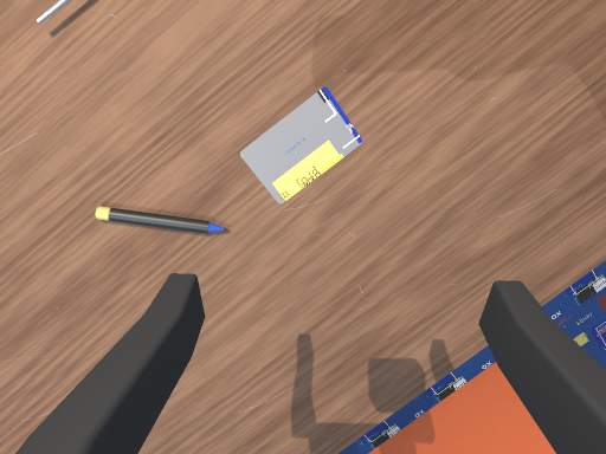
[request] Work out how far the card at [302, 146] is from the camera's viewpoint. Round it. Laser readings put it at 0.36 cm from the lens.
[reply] Roughly 31 cm. The 0.36 cm figure must have the wrong number or unit.
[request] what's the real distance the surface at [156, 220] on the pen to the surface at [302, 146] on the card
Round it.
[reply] 13 cm.
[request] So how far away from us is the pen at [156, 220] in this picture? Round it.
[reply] 30 cm.
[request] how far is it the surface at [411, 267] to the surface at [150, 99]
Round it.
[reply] 26 cm.
